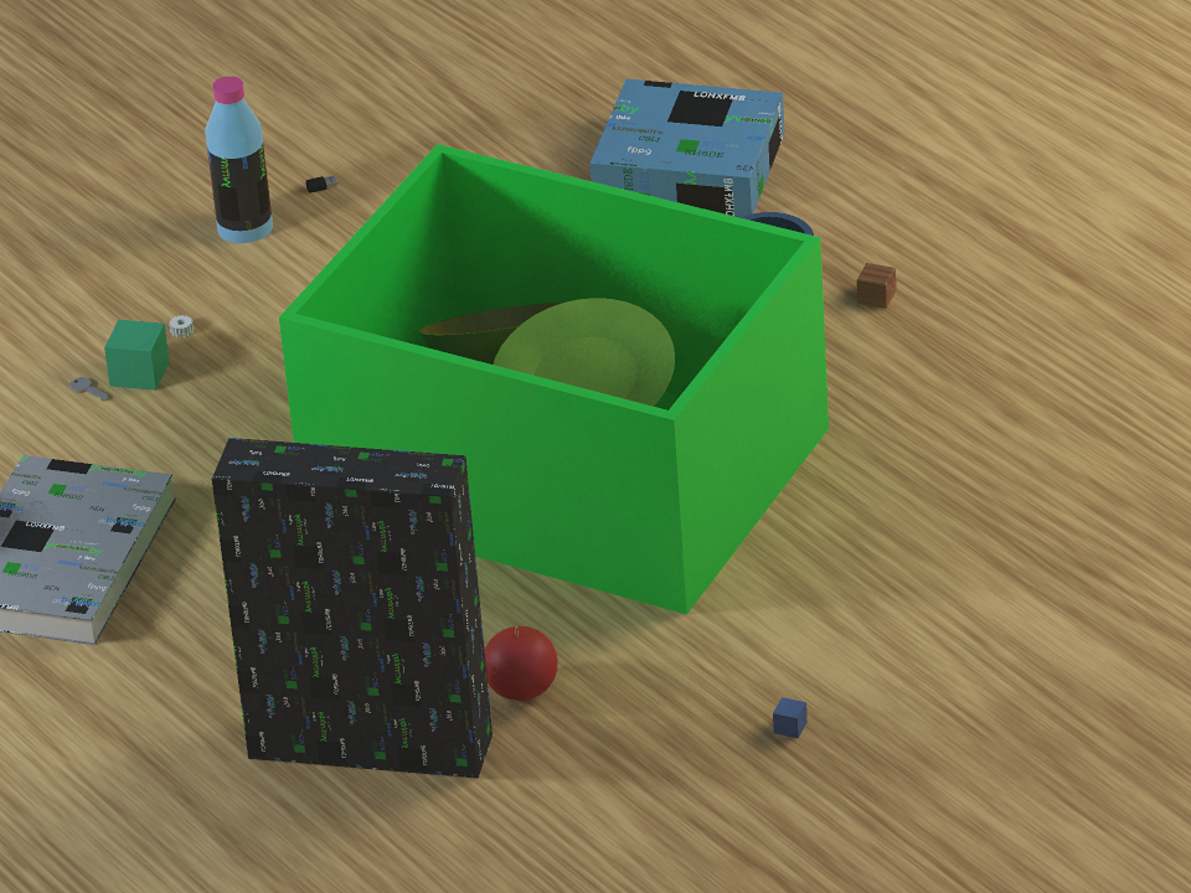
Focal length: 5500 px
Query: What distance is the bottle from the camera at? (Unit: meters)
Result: 5.39 metres.
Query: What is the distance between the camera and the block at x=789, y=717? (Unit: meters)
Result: 4.8 metres.
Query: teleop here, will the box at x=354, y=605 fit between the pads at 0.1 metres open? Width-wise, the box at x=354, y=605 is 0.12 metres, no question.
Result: No.
